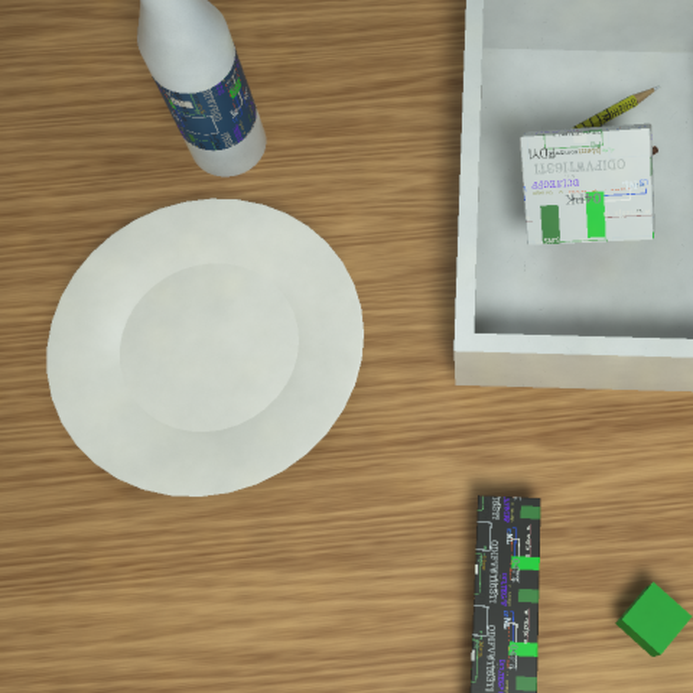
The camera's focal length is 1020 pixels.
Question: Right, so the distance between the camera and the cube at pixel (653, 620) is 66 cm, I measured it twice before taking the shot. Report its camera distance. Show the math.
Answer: Depth = 66.0 cm (given)
There's nothing to calculate: the depth is 66.0 cm.
